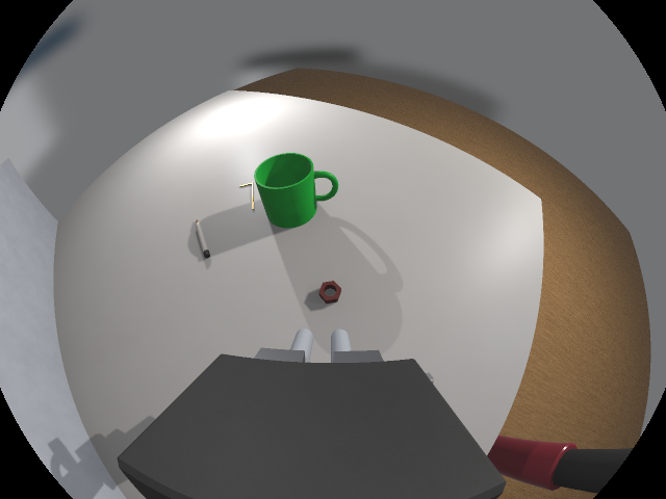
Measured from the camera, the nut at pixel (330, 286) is 295 millimeters away.
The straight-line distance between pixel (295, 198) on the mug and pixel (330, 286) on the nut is 132 millimeters.
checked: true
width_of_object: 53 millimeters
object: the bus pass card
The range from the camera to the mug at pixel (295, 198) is 308 millimeters.
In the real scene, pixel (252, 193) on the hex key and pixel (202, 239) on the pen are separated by 130 millimeters, point to point.
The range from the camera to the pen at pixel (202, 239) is 337 millimeters.
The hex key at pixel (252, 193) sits 403 millimeters from the camera.
